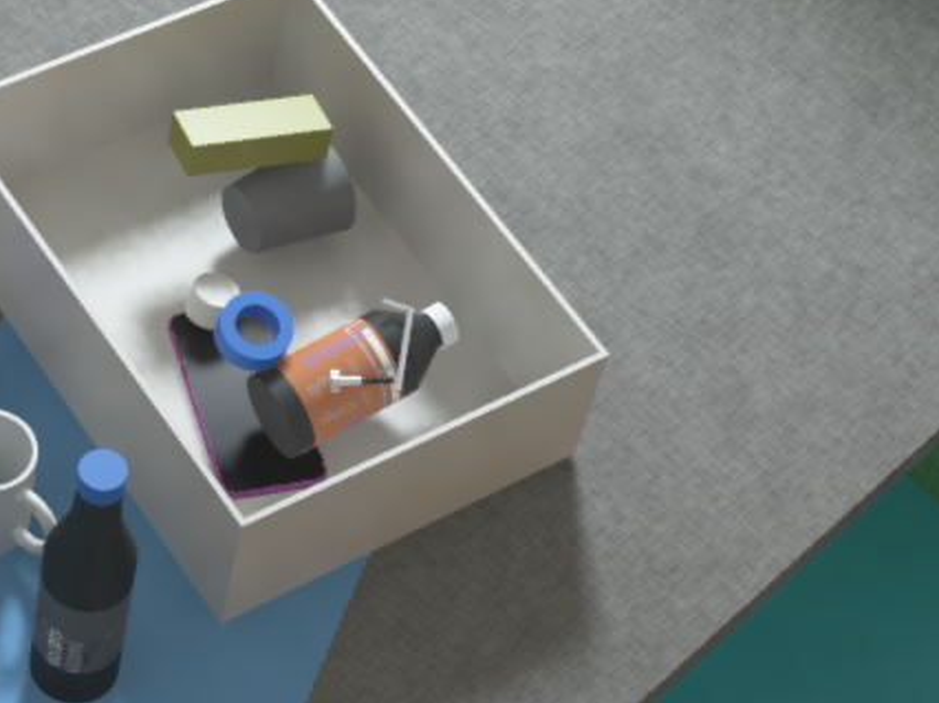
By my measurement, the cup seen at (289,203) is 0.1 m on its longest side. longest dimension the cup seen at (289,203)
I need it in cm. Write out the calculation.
Actual size = 10.0 cm (as stated)
No estimate is needed, so the answer is 10.0 cm.
